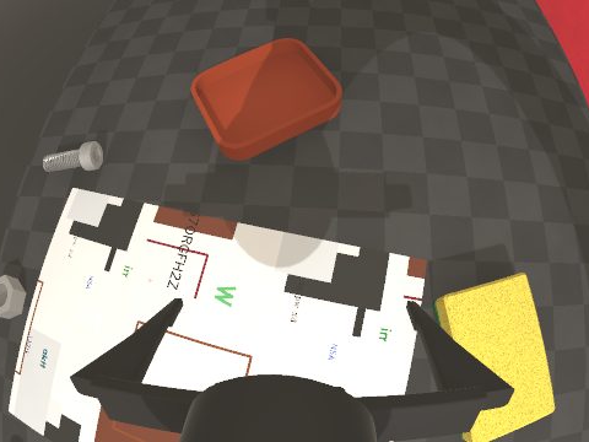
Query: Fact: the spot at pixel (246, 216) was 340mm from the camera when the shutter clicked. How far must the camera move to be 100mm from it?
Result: 240mm
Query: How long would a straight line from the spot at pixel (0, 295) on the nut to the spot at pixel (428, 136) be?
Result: 528mm
